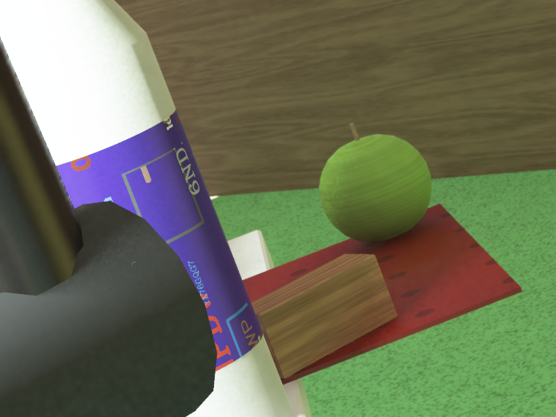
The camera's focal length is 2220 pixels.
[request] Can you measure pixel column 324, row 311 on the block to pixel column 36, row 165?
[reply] 33.2 cm
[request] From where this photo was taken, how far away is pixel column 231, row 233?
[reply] 525.7 cm
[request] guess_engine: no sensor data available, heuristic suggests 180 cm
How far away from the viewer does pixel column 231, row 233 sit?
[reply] 525.7 cm
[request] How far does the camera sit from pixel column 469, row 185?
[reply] 482 cm
